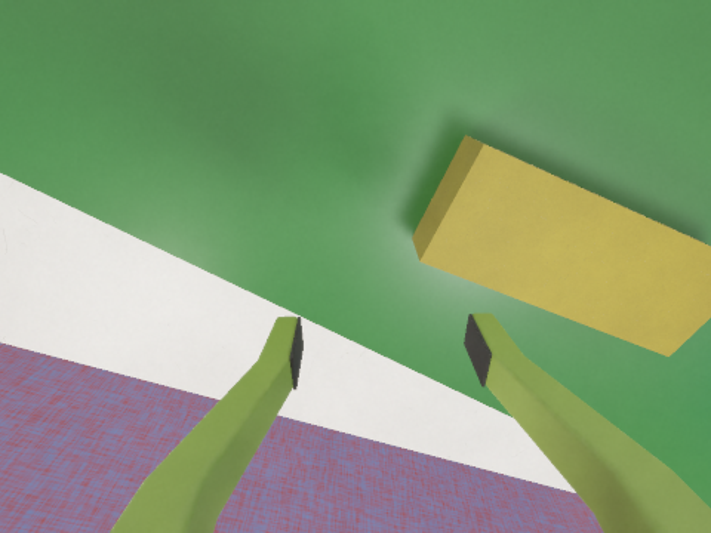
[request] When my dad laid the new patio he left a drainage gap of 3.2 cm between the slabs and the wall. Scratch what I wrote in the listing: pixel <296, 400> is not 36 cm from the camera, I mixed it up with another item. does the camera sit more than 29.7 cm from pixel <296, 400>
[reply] no
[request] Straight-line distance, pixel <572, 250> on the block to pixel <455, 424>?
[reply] 16.2 cm
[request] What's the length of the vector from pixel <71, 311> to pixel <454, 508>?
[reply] 63.8 cm
